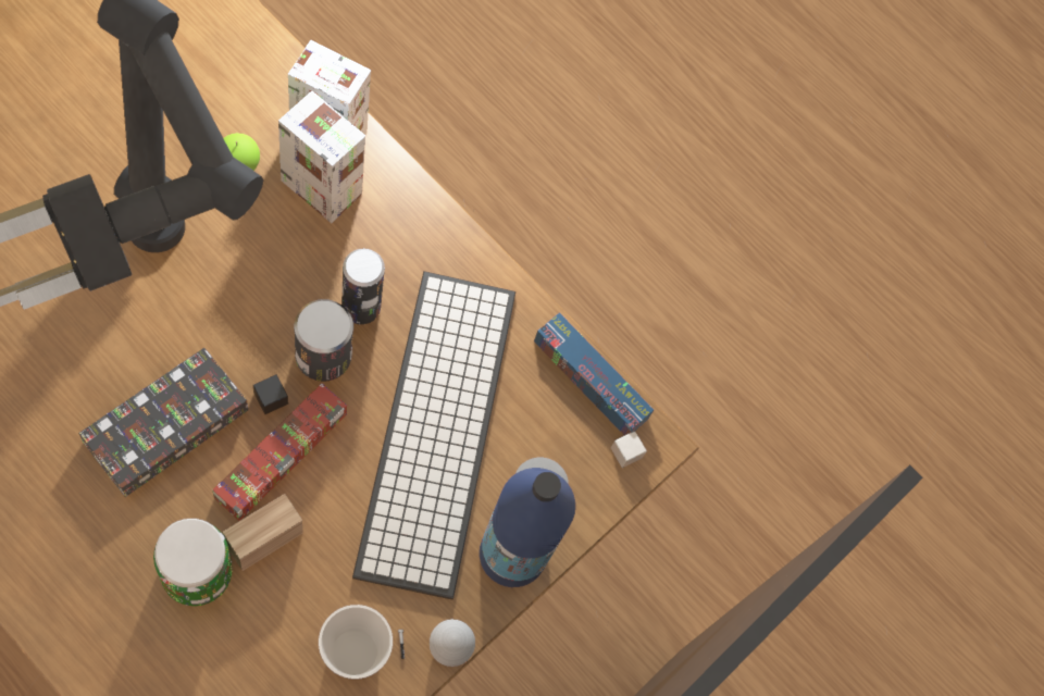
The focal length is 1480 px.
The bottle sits 1.66 m from the camera.
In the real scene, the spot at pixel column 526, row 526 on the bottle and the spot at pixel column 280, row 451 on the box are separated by 0.38 m, point to point.
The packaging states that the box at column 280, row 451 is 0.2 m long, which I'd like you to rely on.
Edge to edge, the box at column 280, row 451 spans 0.05 m.
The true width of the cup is 0.09 m.
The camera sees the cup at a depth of 1.84 m.
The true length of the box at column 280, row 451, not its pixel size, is 0.2 m.
